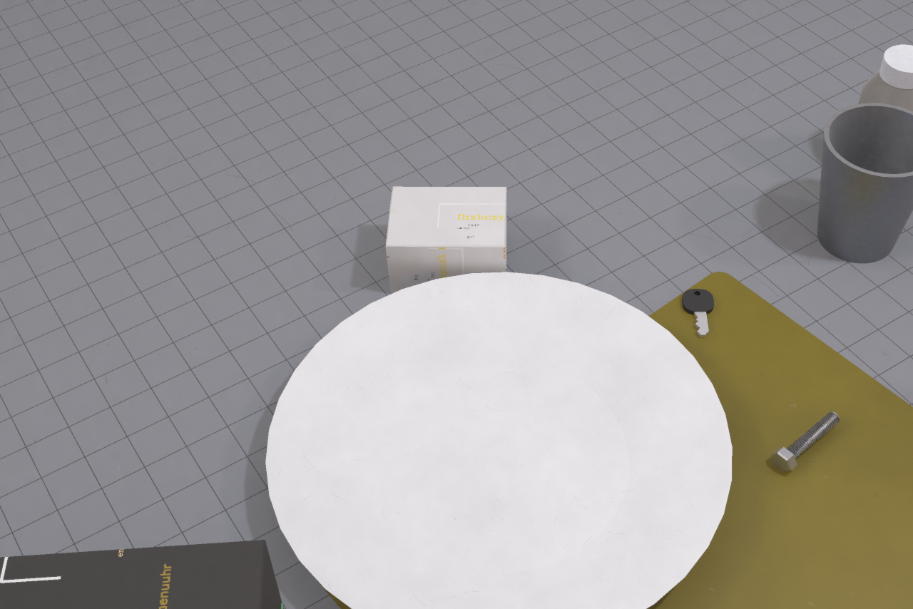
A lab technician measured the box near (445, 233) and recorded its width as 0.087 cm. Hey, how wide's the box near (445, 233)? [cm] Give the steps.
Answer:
0.087 cm can't be right, so I'll go by the picture.
Distance from the camera ≈ 77.6 cm
Endpoints: (386, 239), (506, 239)
Span in pixels = 506 - 386 = 120 px
Focal length ≈ 1250 px
Real span = distance from the camera * span in pixels / focal length = 77.6 * 120 / 1250 = 7.4 cm
